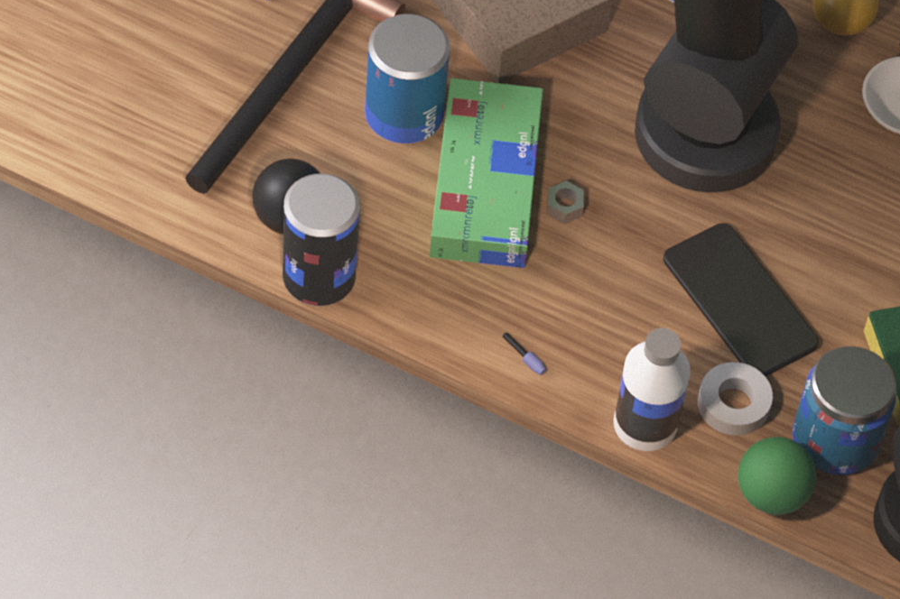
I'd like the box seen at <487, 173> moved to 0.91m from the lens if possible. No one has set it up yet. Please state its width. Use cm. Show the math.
Depth ~ 277.9 cm
Edges: (439, 167), (533, 178)
Size in pixels = sqrt((533 - 439)**2 + (178 - 167)**2) = 95 px
Focal length ~ 3050 px
Actual size = depth * size in pixels / focal length = 277.9 * 95 / 3050 = 8.7 cm
